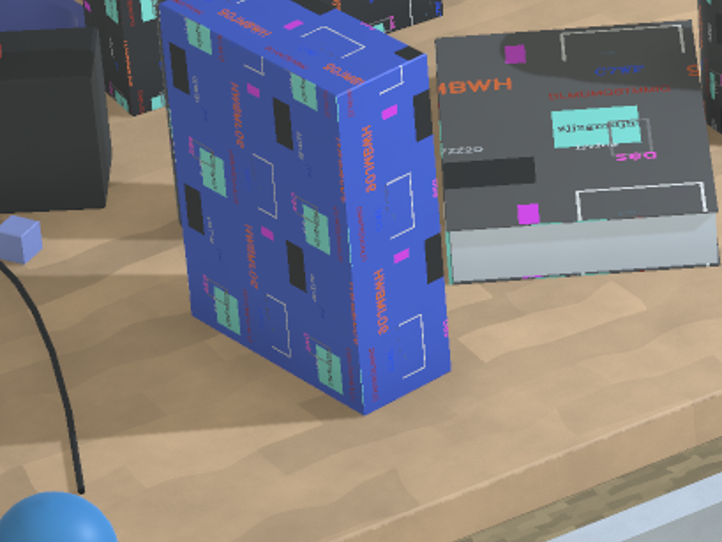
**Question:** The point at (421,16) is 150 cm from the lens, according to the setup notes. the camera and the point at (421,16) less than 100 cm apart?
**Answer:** No

